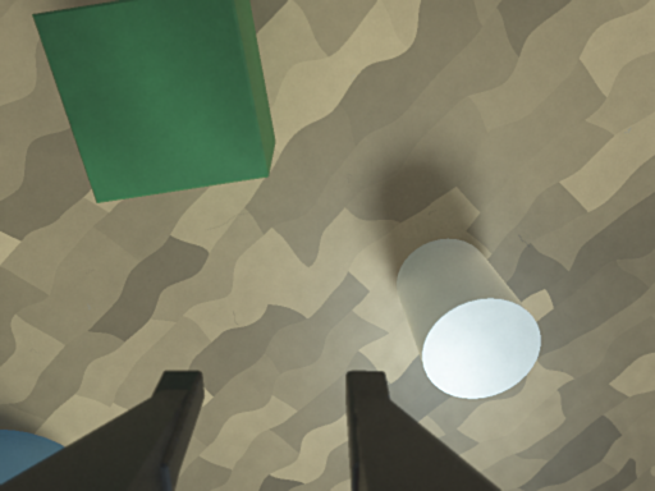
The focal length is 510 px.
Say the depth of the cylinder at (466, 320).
About 16.2 cm.

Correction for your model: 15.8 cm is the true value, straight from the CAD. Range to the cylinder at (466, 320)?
15.8 cm.

